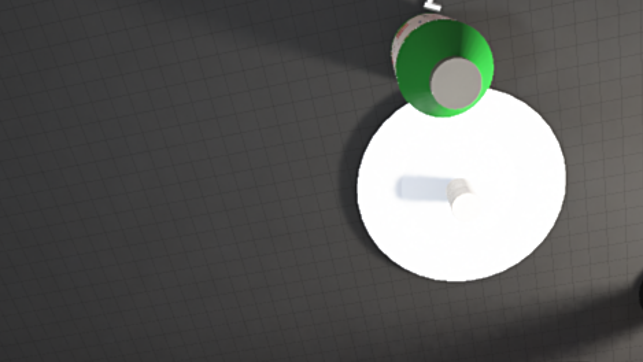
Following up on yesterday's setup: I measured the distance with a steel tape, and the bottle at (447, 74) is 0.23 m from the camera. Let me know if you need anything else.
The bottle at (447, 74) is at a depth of 0.23 m.
